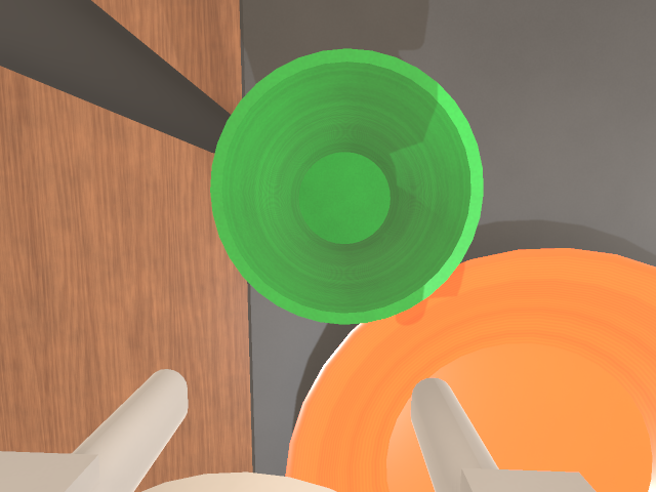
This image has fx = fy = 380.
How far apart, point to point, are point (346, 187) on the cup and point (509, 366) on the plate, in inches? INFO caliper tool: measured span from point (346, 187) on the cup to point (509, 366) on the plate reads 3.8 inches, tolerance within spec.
3.8

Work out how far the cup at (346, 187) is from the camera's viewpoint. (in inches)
5.7

